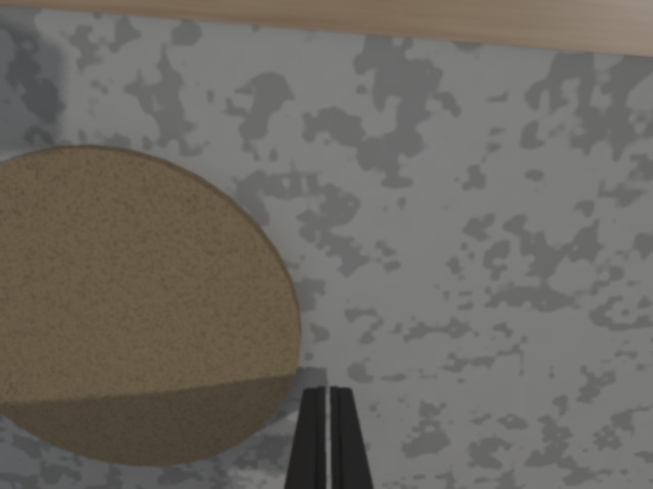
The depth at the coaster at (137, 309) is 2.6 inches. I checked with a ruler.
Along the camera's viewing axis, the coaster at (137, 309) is 2.6 inches out.
